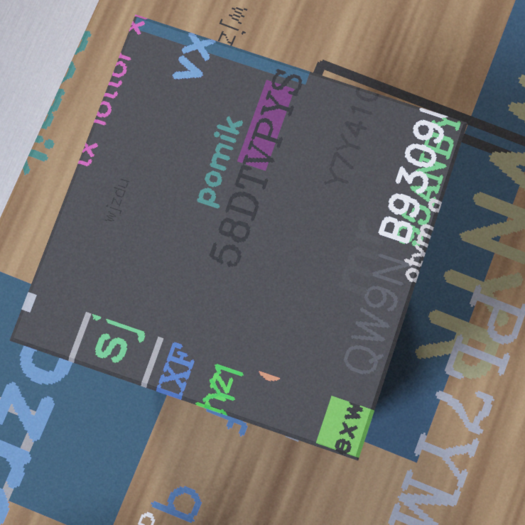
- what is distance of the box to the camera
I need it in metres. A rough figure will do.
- 0.22 m
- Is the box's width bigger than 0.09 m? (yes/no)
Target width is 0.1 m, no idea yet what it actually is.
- no
